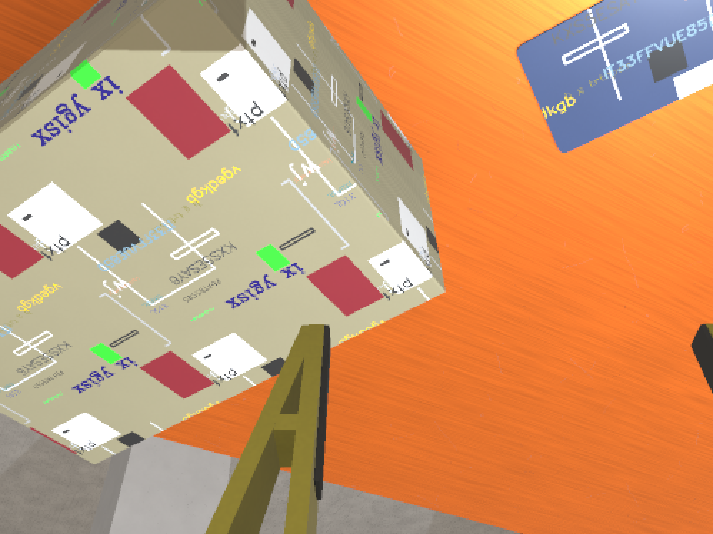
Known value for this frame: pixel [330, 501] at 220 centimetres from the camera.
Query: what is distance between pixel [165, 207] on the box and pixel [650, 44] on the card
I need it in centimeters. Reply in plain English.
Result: The straight-line distance between pixel [165, 207] on the box and pixel [650, 44] on the card is 18.7 centimetres.
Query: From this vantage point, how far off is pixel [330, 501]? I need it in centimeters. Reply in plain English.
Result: Pixel [330, 501] has a depth from the camera of 220 centimetres.
